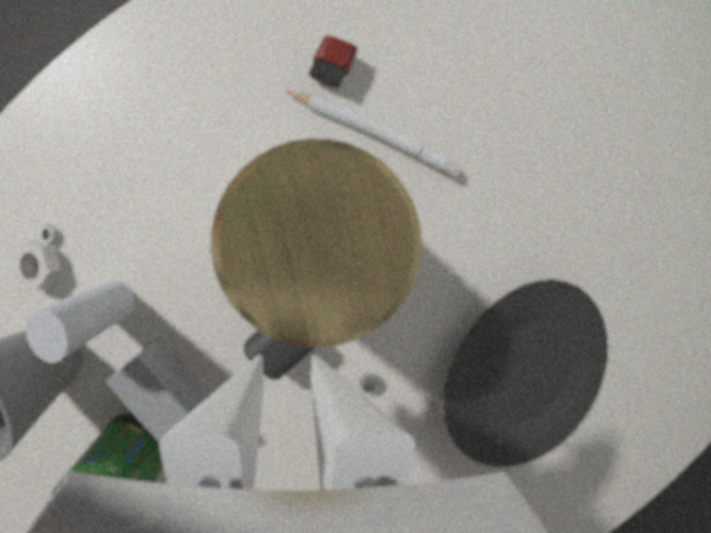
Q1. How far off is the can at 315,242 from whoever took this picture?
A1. Around 125 mm.

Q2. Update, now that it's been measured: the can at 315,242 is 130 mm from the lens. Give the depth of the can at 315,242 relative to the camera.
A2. It's 130 mm away.

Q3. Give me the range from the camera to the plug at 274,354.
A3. Depth: 222 mm.

